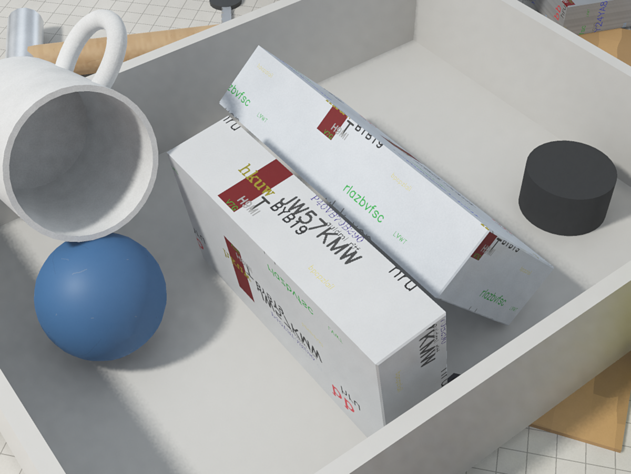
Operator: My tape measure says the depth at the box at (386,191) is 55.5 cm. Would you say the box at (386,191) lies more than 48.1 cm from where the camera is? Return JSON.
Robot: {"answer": true}
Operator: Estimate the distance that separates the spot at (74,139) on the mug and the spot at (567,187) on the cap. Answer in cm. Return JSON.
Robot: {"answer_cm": 35.1}
